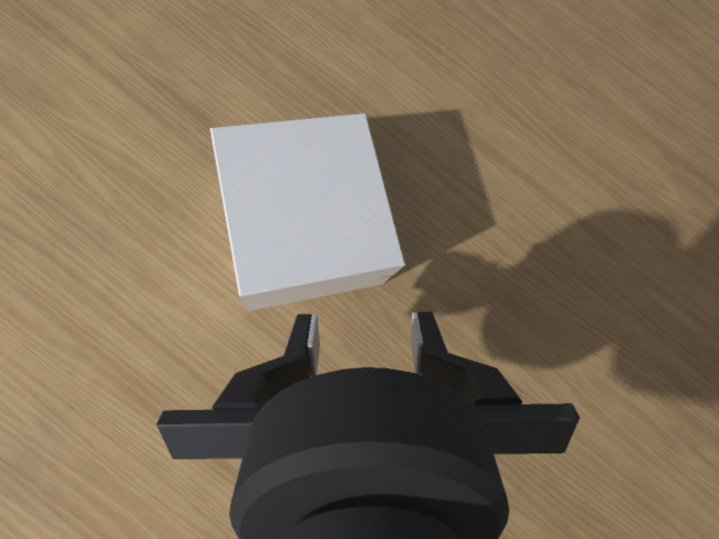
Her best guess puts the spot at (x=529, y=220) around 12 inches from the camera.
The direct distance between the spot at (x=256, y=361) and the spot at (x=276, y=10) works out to 8.7 inches.
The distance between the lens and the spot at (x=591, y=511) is 8.6 inches.
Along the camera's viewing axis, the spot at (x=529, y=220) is 10.1 inches out.
